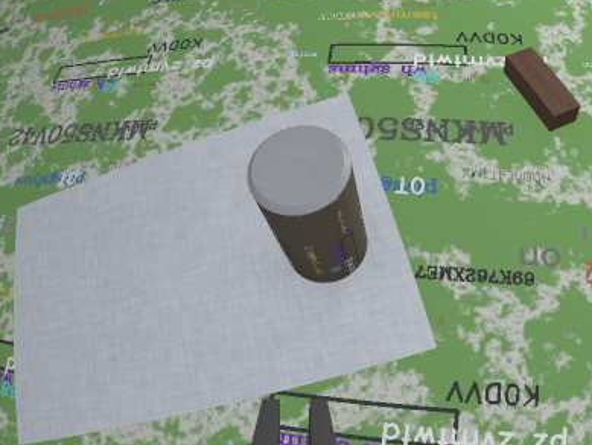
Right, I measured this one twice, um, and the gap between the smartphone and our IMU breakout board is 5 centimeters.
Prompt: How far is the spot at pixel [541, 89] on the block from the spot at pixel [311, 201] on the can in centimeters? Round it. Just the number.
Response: 27

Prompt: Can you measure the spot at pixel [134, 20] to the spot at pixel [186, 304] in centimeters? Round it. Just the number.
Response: 40

